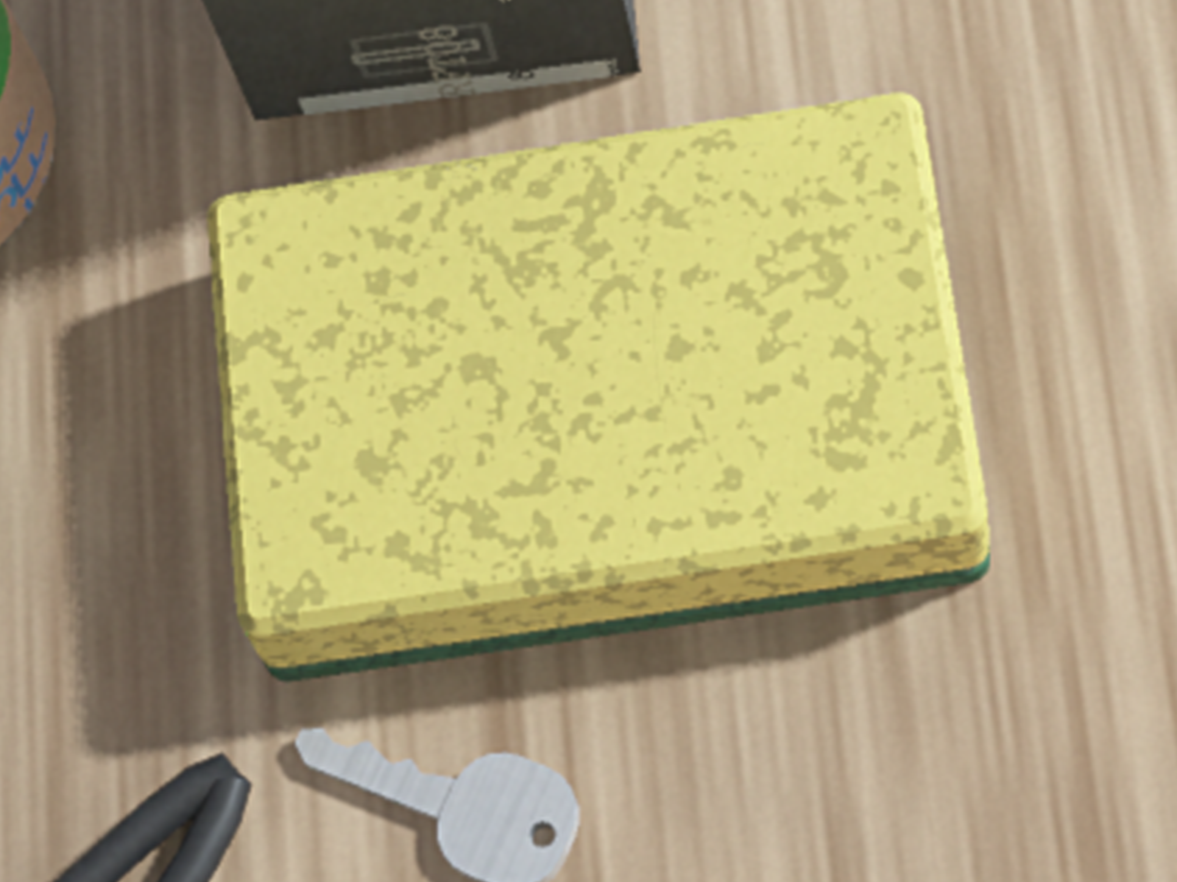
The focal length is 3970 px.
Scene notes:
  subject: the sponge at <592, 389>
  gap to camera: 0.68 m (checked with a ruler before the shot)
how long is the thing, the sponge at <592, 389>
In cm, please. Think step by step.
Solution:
Distance from the camera = 68.0 cm (as stated)
Edges: (224, 441), (955, 335)
Span in the image = sqrt((955 - 224)^2 + (441 - 335)^2) = 739 px
Physical span = distance from the camera * span in the image / focal length = 68.0 * 739 / 3970 = 12.7 cm
